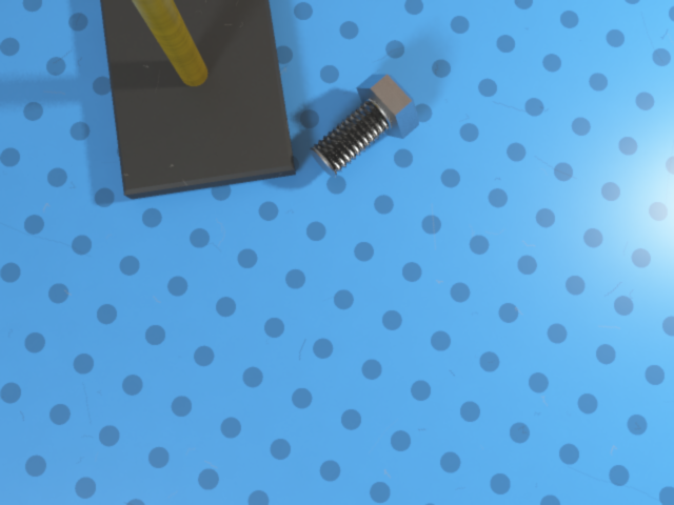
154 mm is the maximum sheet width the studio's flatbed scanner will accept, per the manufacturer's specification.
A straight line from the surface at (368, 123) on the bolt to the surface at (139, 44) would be 125 mm long.
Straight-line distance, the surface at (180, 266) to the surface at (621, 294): 233 mm.
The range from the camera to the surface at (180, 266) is 286 mm.
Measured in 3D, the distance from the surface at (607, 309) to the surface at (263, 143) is 199 mm.
